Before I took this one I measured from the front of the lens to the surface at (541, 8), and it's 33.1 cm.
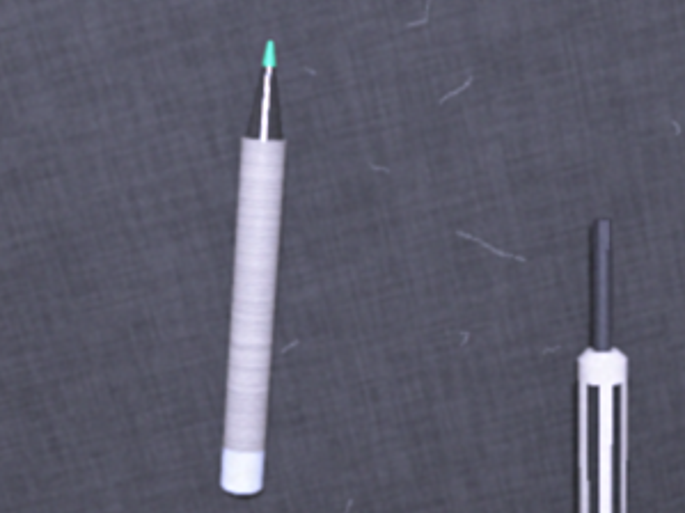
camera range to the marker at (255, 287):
32.5 cm
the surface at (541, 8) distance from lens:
33.1 cm
